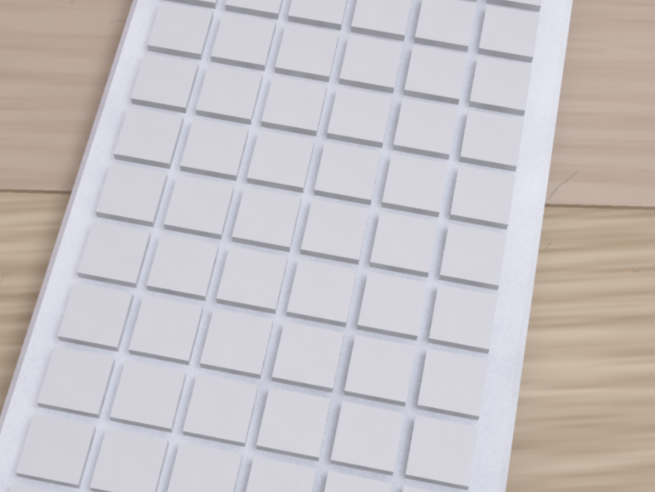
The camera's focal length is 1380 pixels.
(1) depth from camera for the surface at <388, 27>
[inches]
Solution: 16.1 inches
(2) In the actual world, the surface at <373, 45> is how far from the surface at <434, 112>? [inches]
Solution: 1.1 inches
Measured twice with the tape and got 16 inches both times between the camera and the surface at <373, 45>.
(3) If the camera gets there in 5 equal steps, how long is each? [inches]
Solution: 3.2 inches
